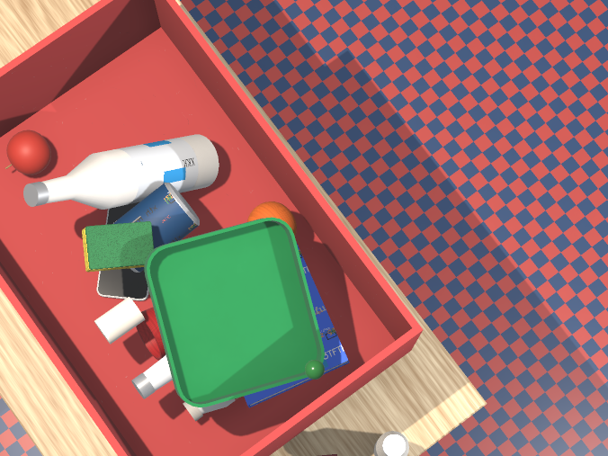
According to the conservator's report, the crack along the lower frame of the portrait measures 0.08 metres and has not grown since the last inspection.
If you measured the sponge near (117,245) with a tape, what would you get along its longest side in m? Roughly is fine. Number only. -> 0.1
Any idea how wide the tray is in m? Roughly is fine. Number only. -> 0.2
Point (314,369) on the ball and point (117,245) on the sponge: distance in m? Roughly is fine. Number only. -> 0.3
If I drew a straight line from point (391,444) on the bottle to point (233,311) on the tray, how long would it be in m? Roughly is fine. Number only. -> 0.3
